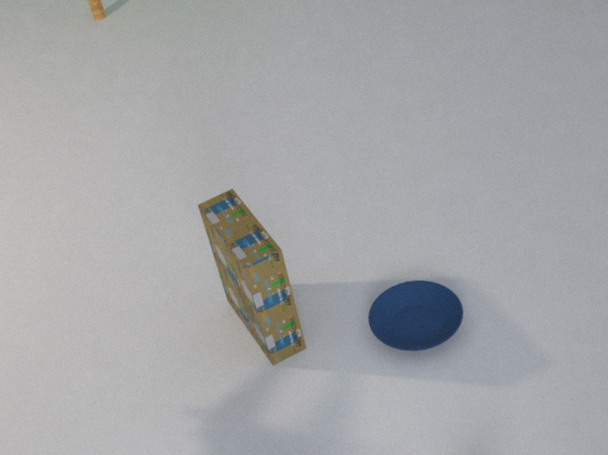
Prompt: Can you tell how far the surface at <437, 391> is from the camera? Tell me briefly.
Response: It's about 1.57 meters away.

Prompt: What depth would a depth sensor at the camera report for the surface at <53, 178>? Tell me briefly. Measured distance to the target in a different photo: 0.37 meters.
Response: Close to 2.09 meters.

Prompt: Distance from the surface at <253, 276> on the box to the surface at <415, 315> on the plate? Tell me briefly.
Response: I get 0.29 meters.

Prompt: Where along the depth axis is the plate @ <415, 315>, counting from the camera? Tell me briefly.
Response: I'd say 1.68 meters.

